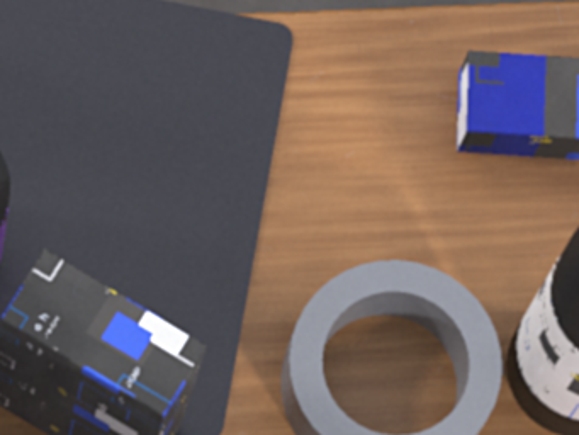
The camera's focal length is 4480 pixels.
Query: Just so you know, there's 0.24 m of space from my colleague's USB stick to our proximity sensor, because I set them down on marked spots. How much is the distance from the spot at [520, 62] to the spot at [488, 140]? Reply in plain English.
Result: About 0.04 m, straight-line.
